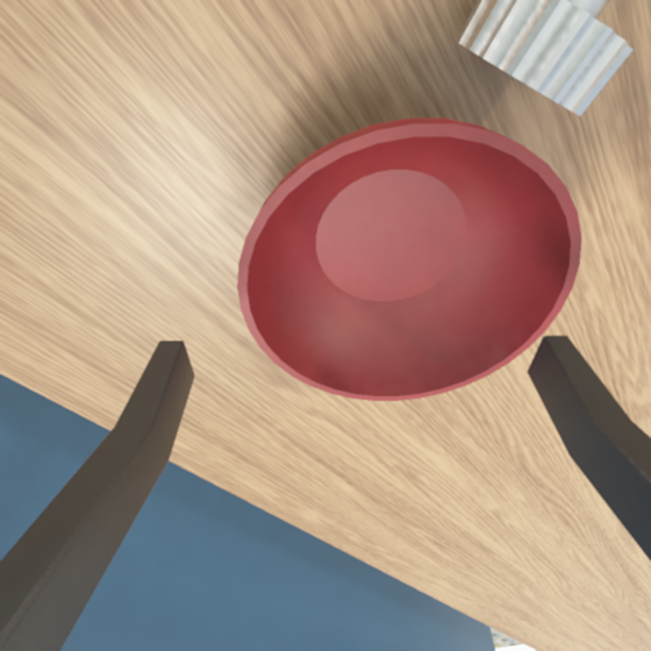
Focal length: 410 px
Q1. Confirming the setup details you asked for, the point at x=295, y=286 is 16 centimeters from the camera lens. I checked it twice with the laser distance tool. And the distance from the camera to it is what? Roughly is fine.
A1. 16 centimeters

